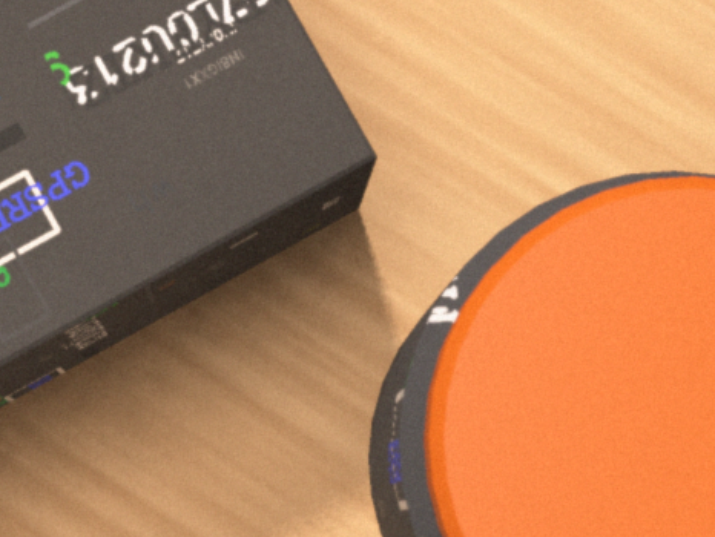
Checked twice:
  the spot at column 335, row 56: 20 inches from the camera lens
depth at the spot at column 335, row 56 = 20 inches
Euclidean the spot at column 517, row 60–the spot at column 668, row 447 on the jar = 5.8 inches
